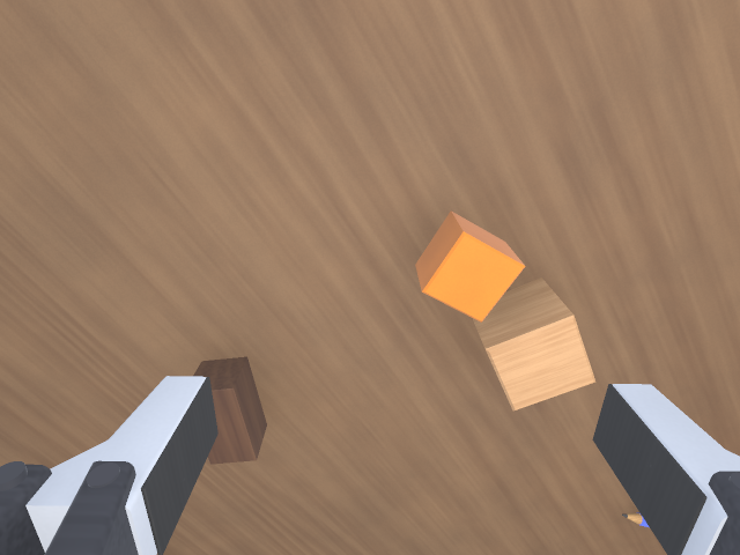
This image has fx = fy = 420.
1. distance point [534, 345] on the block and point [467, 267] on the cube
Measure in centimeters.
about 4.7 cm
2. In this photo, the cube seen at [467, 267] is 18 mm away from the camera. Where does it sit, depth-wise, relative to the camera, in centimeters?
18 mm can't be right. It looks like about 18.1 cm.
